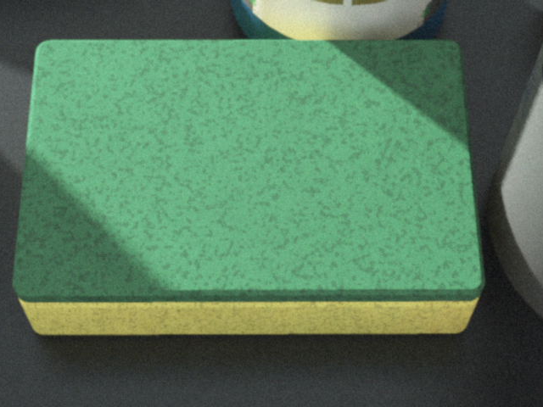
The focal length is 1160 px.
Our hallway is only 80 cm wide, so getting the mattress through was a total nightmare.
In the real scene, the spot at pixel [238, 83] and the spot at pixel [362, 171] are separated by 4 cm, point to point.
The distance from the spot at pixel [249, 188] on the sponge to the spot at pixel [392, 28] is 6 cm.
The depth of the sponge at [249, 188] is 27 cm.
